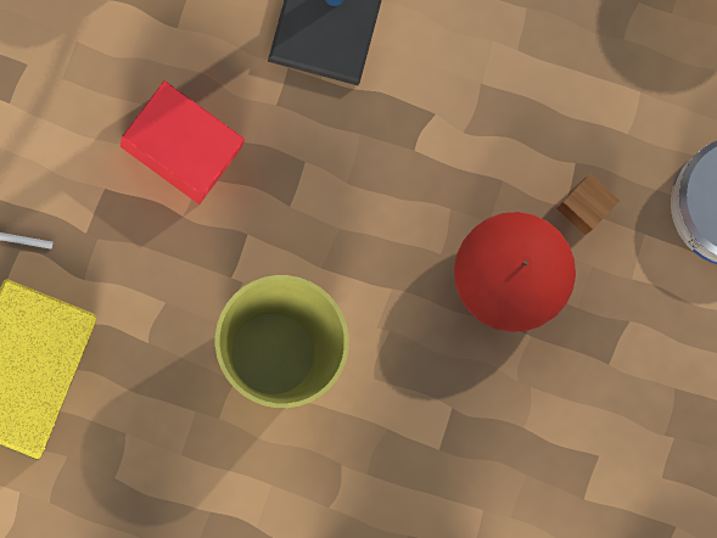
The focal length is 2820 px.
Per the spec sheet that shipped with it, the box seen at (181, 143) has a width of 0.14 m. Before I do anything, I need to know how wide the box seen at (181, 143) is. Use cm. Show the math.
Real size ≈ 14.0 cm (given)
No estimate is needed, so the answer is 14.0 cm.
